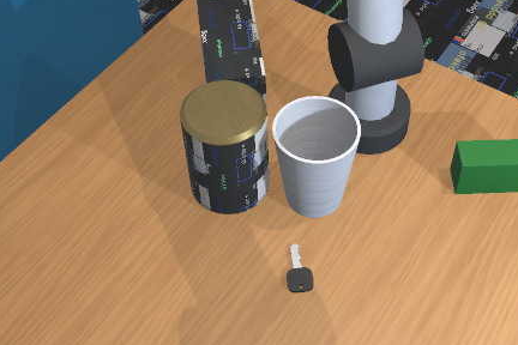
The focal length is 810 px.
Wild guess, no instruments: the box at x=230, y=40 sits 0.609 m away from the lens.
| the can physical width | 0.071 m |
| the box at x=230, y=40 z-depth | 0.797 m |
